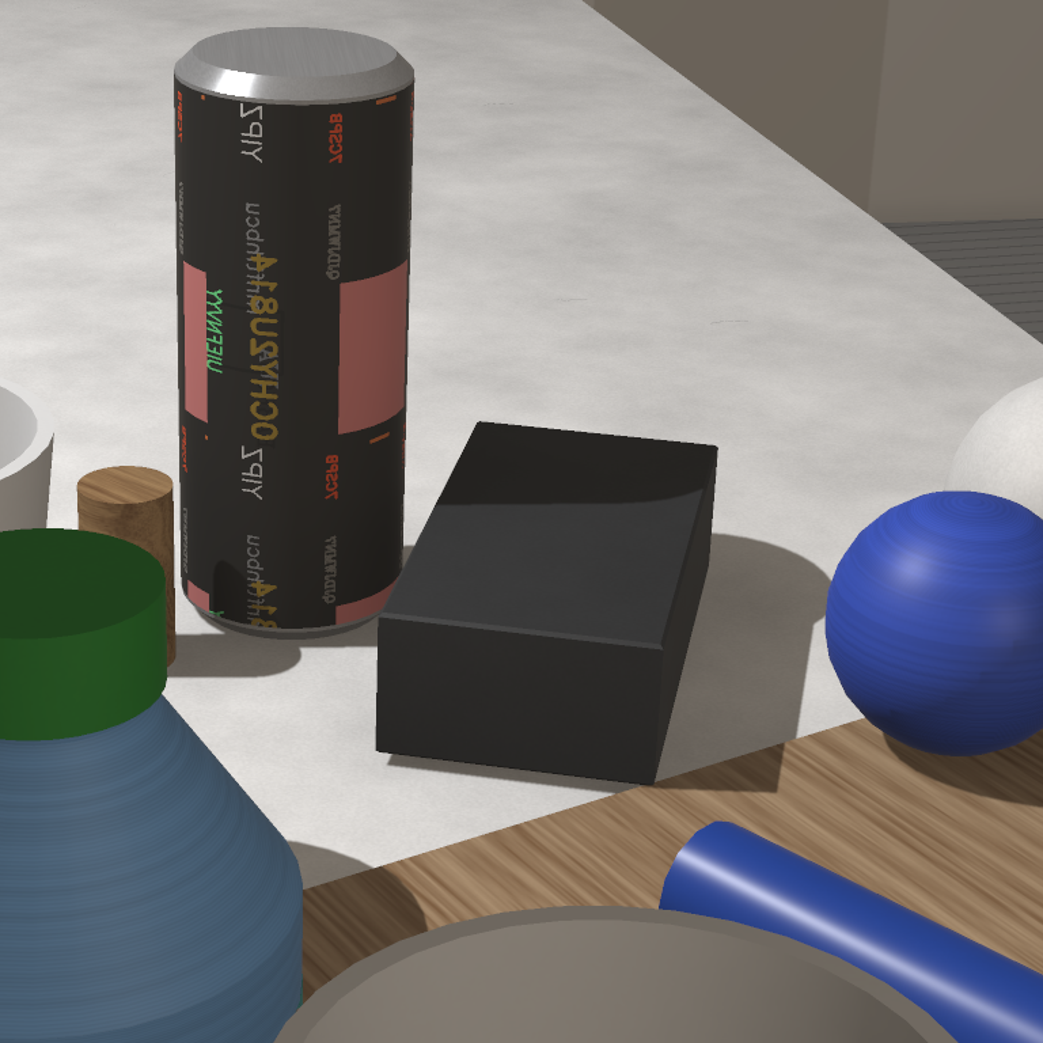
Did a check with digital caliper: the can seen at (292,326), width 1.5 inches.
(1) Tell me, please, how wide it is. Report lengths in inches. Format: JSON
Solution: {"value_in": 1.5}
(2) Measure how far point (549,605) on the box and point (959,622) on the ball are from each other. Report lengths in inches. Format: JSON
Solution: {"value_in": 2.5}
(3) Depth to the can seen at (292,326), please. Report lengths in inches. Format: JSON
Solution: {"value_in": 16.3}
